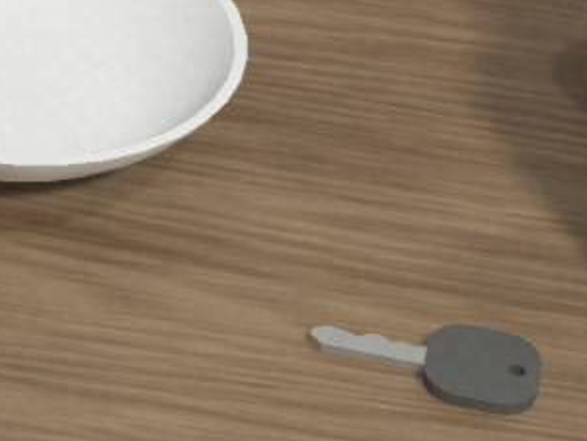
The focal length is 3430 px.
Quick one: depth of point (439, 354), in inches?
approximately 31.2 in

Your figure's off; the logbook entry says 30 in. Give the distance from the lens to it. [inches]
30 in

